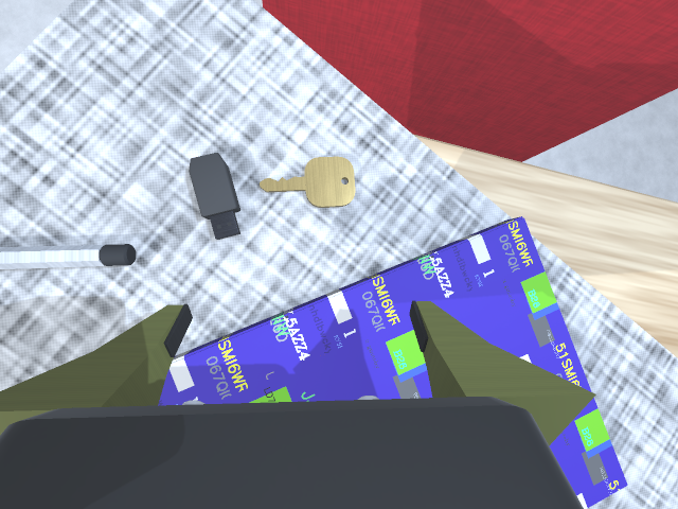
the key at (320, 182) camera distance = 16.4 cm
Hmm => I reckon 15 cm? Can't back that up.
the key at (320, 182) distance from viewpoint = 16.4 cm
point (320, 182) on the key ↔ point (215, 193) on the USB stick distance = 5.4 cm
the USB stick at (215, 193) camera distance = 15.1 cm
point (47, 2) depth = 100.6 cm
